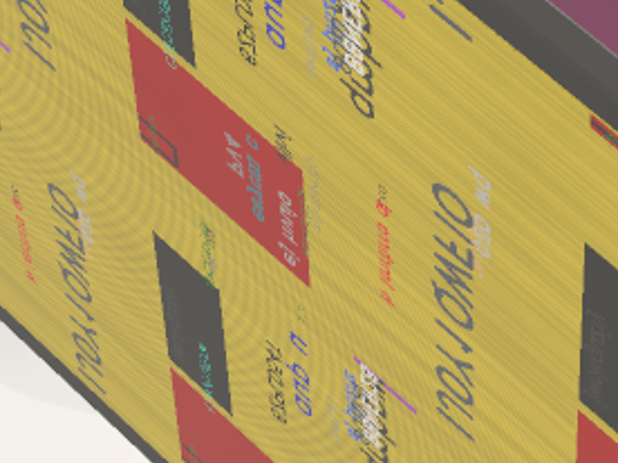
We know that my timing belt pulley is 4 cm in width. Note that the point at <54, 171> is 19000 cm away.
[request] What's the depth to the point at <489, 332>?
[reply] Approximately 77 cm
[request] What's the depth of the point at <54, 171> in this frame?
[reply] Roughly 92 cm. The 19000 cm figure must have the wrong number or unit.
